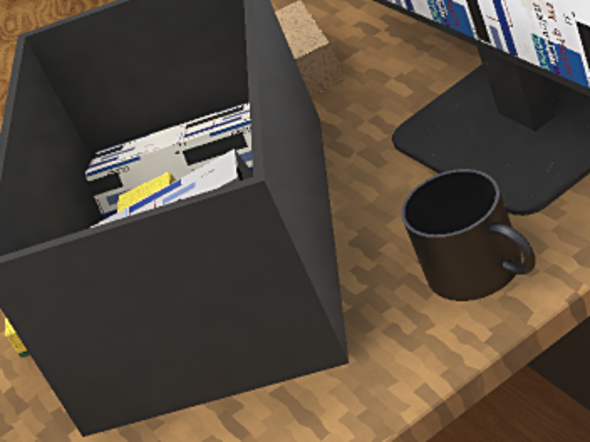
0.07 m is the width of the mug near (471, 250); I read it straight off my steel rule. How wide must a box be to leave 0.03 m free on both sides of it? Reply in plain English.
That would be 0.13 m.

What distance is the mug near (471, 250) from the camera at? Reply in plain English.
The scene depth at the mug near (471, 250) is 1.05 m.

